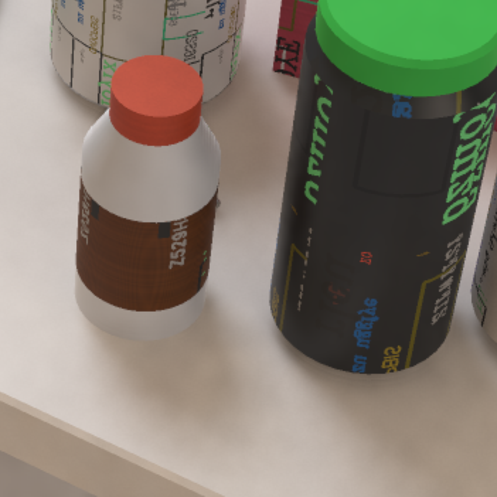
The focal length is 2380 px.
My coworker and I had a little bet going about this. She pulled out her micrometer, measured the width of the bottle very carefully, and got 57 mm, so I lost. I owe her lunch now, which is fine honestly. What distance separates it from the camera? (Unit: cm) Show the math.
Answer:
True size = 5.7 cm (your figure)
Endpoints: (80, 192), (215, 203)
Size in pixels = sqrt((215 - 80)^2 + (203 - 192)^2) = 135 px
Distance = focal length * true size / size in pixels = 2380 * 5.7 / 135 = 100.5 cm
